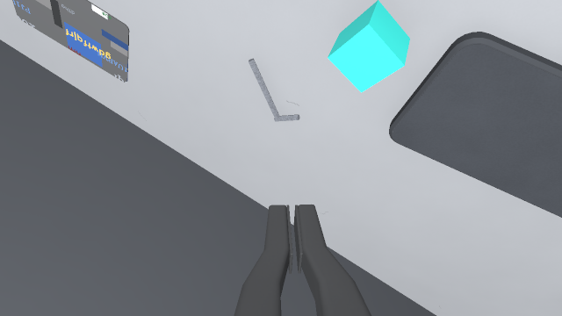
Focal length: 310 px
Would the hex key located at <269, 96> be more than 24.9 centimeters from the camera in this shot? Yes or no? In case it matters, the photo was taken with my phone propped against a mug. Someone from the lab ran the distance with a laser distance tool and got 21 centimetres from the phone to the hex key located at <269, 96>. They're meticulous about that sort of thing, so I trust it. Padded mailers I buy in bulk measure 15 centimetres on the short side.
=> no
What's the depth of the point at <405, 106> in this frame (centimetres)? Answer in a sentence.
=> That's 17.5 centimeters.
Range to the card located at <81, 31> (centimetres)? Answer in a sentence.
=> That's 23.1 centimeters.
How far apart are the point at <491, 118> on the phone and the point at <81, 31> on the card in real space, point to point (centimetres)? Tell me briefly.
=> Straight line: 27.3 centimeters.
